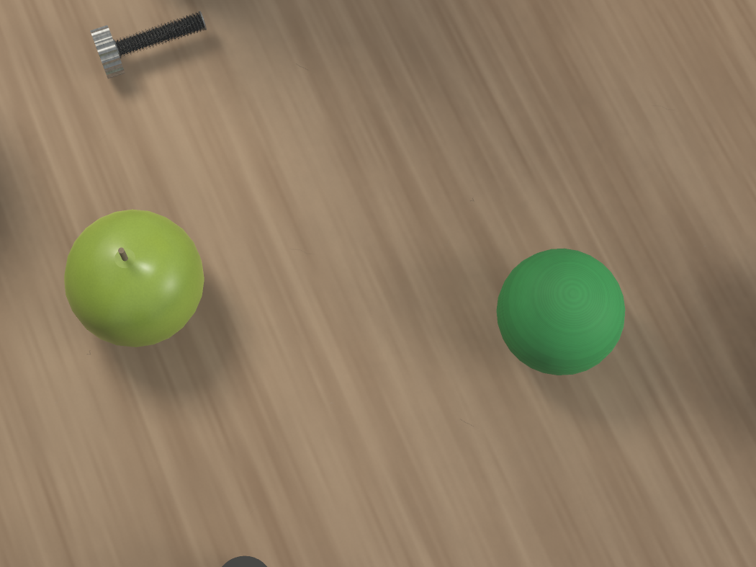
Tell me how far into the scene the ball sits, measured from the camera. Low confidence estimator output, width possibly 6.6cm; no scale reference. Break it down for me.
Actual size ≈ 5.4 cm
Endpoints: (497, 311), (624, 311)
Apparent size = 624 - 497 = 127 px
Focal length ≈ 1190 px
Depth = focal length * actual size / apparent size = 1190 * 5.4 / 127 = 50.6 cm
